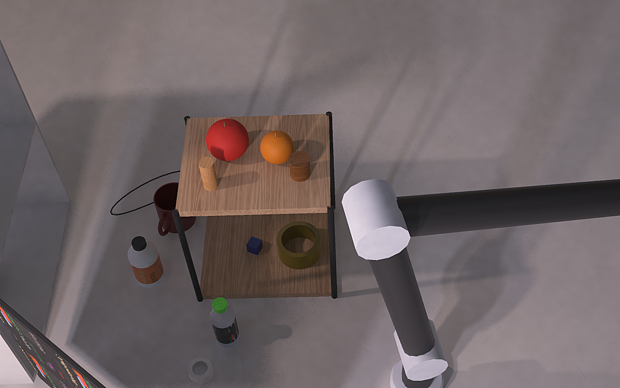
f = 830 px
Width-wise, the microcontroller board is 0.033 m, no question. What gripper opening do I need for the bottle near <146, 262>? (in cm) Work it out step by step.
Distance from the camera ≈ 178.6 cm
Edge pixels: (131, 266), (159, 256)
Span in pixels = √((159 - 131)² + (266 - 256)²) = 30 px
Actual span = distance from the camera · span in pixels / focal length = 178.6 · 30 / 830 = 6.5 cm
